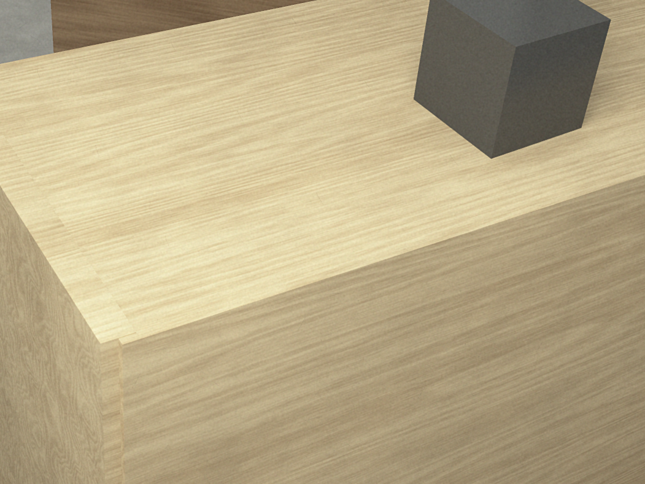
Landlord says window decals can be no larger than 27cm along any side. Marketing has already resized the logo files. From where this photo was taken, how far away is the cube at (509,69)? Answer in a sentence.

I'd say 51.7cm.

